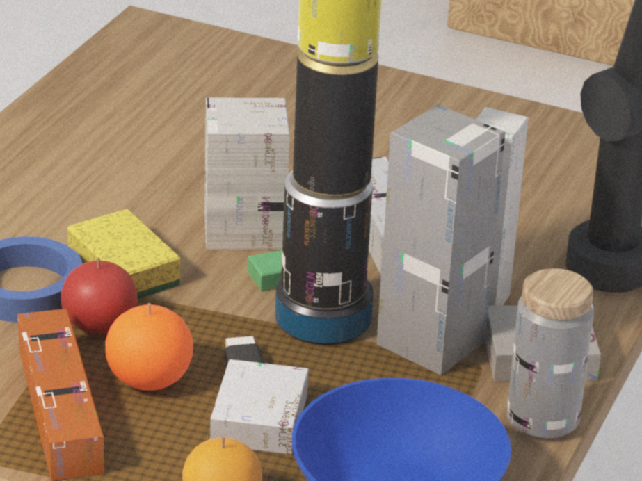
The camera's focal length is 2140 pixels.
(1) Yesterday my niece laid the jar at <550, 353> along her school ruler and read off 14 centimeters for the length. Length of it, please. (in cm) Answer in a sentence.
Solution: The longest visible dimension of the jar at <550, 353> is 14 cm.
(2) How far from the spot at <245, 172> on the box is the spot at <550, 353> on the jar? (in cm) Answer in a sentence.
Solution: The direct distance between the spot at <550, 353> on the jar and the spot at <245, 172> on the box works out to 37 cm.
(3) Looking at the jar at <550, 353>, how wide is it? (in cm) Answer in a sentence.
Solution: The true width of the jar at <550, 353> is 6 cm.
